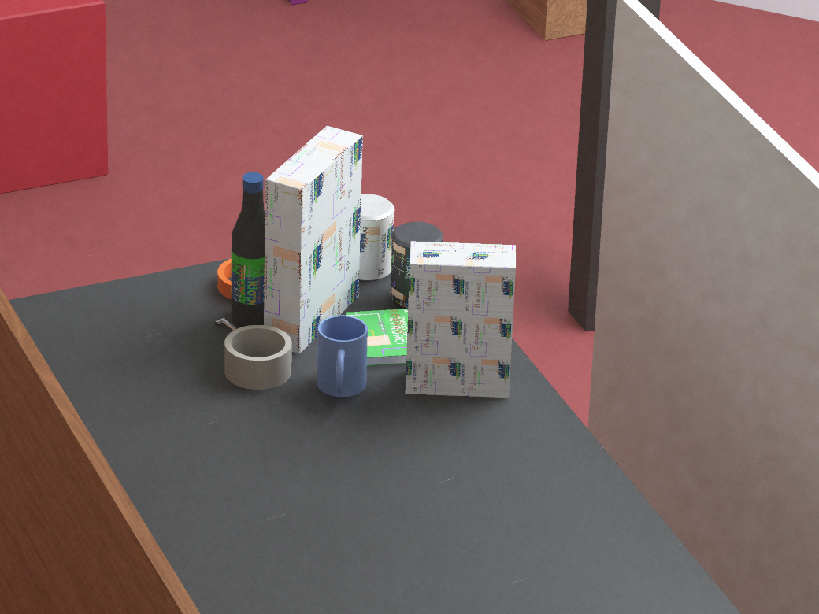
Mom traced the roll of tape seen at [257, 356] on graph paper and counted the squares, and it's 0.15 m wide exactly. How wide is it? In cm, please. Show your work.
Actual span ≈ 15.0 cm, as given
So the width is 15.0 cm.
